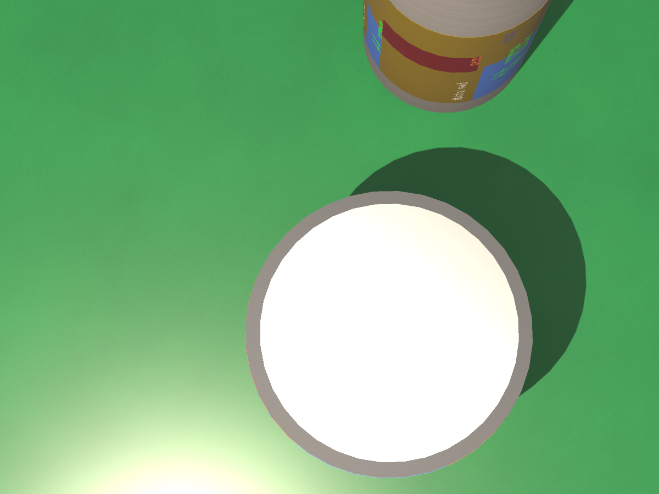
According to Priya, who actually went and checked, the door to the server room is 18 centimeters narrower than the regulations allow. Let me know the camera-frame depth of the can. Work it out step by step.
Actual span ≈ 7.3 cm
Edges: (245, 334), (532, 334)
Apparent span = 532 - 245 = 287 px
Focal length ≈ 1570 px
Distance = focal length * actual span / apparent span = 1570 * 7.3 / 287 = 39.9 cm
